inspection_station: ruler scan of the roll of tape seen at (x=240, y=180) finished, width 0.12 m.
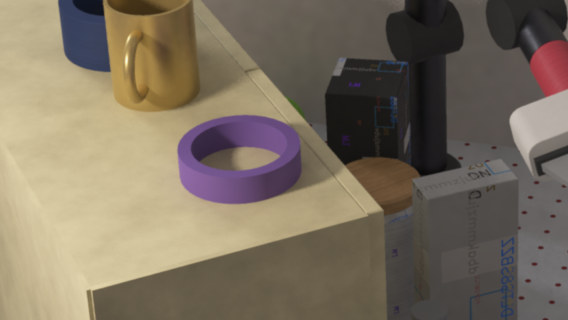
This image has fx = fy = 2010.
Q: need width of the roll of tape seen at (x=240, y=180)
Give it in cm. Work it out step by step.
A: True size = 12.0 cm (your figure)
Answer: 12.0 cm
